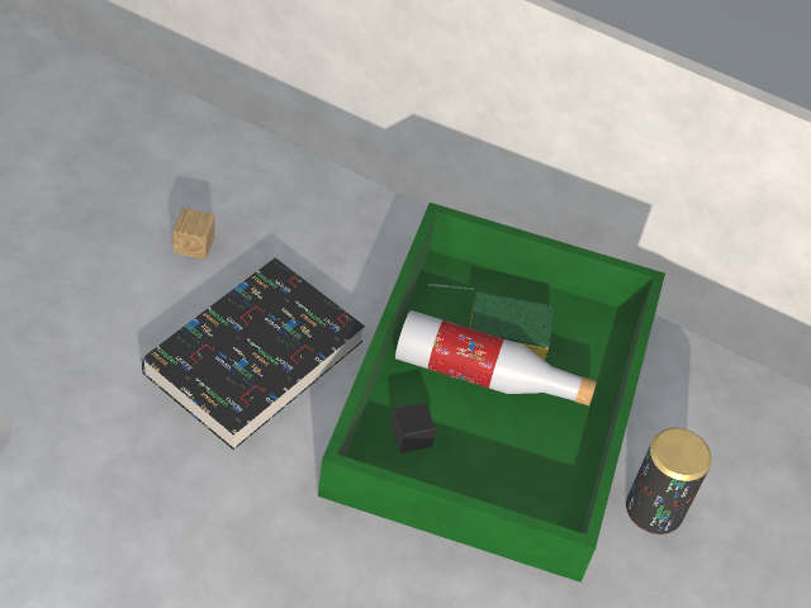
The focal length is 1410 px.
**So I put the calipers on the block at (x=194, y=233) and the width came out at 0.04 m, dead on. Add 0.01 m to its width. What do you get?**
0.05 m

